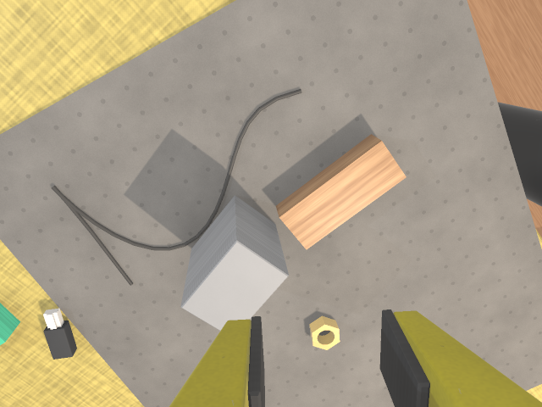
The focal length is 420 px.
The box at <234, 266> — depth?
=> The distance from the camera to the box at <234, 266> is 0.277 m.
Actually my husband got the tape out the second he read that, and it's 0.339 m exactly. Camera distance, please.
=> The box at <234, 266> sits 0.339 m from the camera.
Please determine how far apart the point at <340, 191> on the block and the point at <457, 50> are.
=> The straight-line distance between the point at <340, 191> on the block and the point at <457, 50> is 0.174 m.
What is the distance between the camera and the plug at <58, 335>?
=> In camera coordinates, the plug at <58, 335> has a depth of 0.453 m.
